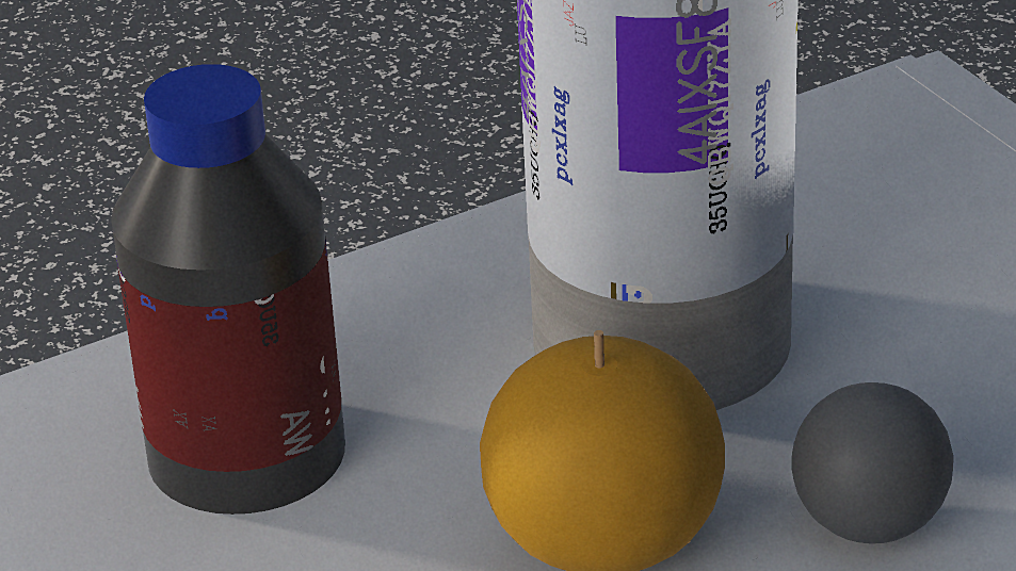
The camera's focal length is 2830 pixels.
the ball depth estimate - 73 centimeters
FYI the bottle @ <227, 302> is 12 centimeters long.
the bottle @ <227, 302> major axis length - 12 centimeters
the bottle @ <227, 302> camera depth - 71 centimeters
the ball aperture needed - 4 centimeters
